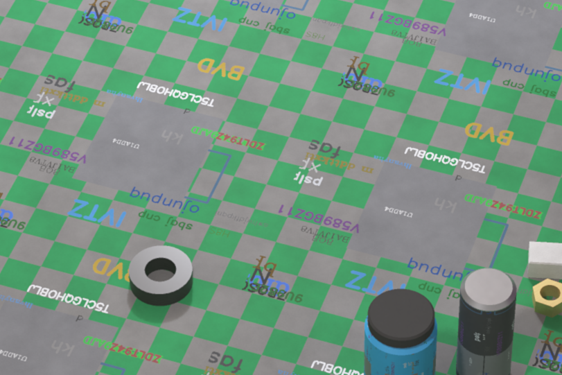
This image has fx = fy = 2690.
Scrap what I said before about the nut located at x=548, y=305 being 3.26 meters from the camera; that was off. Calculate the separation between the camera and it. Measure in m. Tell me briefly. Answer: 2.67 meters, roughly.
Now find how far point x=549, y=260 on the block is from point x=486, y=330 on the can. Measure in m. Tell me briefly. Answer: roughly 0.19 meters
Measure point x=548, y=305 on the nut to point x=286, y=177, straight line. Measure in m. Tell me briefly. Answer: Roughly 0.32 meters.
